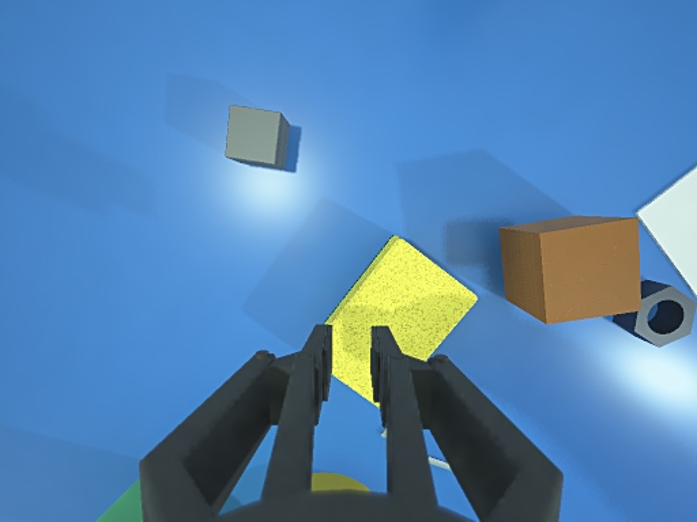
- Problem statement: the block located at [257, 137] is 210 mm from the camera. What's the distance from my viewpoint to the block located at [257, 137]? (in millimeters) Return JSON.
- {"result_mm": 210}
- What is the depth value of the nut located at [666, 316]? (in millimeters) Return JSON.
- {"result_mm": 247}
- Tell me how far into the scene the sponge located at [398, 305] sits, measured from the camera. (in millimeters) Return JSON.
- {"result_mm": 221}
